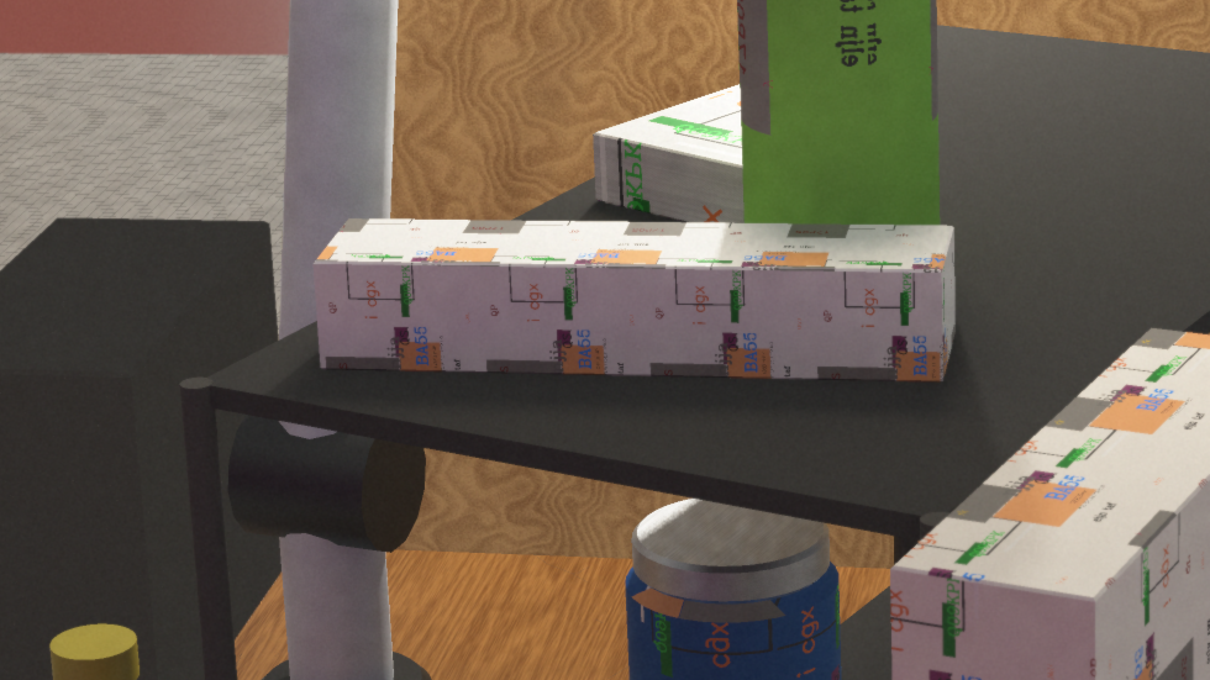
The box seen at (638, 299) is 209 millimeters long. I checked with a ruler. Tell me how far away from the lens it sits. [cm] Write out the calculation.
Actual size = 20.9 cm, as given
Endpoints: (315, 296), (954, 303)
Size in the image = sqrt((954 - 315)^2 + (303 - 296)^2) = 639 px
Focal length ≈ 3610 px
Distance = focal length * actual size / size in the image = 3610 * 20.9 / 639 = 118.1 cm
